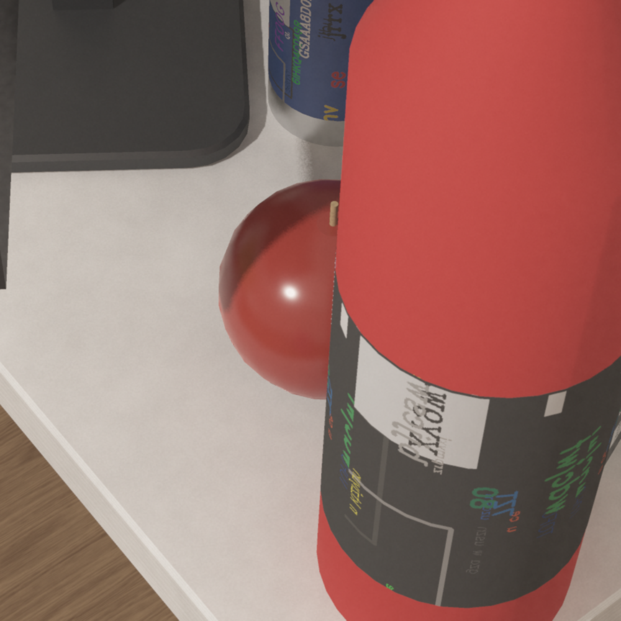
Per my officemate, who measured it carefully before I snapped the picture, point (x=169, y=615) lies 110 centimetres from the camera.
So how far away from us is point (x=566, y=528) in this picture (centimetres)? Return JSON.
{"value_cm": 46}
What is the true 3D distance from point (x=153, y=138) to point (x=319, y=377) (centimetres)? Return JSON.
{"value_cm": 12}
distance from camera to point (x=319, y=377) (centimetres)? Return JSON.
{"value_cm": 52}
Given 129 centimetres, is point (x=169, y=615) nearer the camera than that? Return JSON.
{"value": true}
